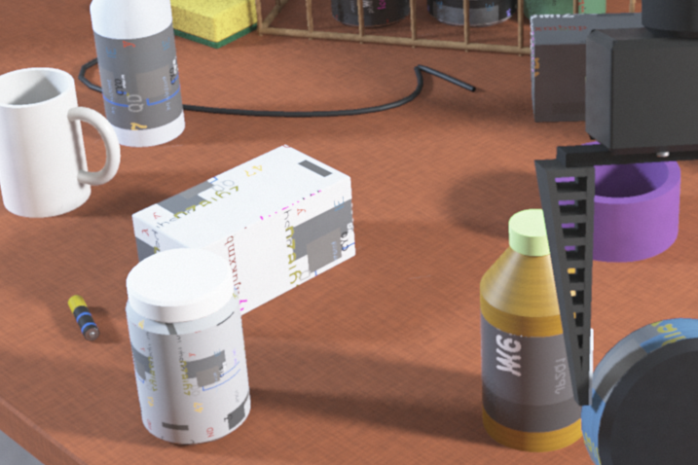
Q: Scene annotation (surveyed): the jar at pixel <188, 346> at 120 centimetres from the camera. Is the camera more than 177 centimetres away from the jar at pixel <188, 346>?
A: no
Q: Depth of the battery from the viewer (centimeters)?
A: 138.3 centimetres
